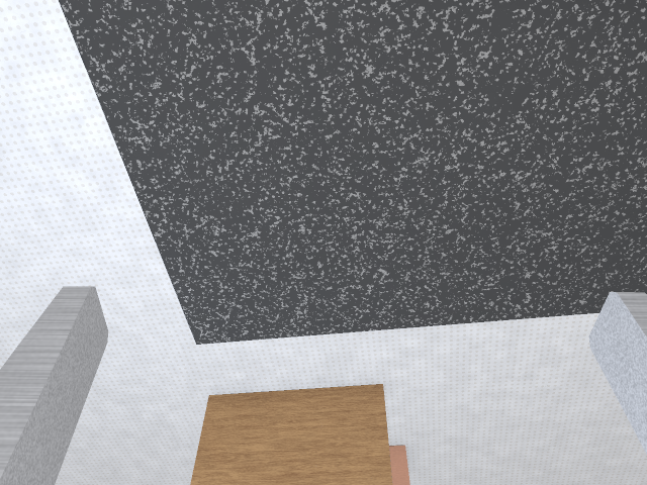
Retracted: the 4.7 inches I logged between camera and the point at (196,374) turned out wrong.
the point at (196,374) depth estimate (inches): 72.6
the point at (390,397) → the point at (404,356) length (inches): 8.5
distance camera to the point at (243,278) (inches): 15.8
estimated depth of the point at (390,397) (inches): 75
